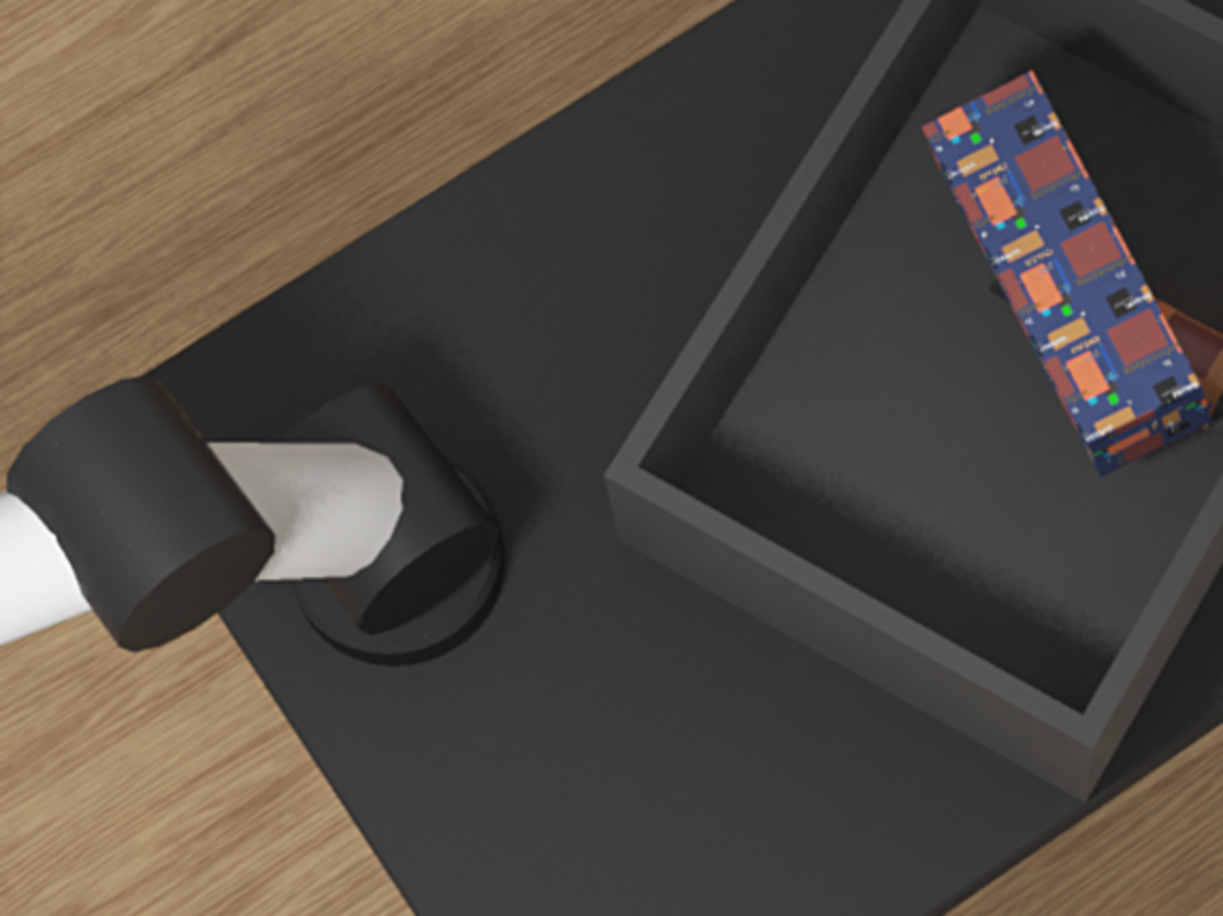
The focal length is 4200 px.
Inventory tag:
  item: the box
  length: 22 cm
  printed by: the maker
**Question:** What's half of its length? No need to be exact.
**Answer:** That would be 11 cm.

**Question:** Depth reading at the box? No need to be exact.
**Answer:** 234 cm from the camera.

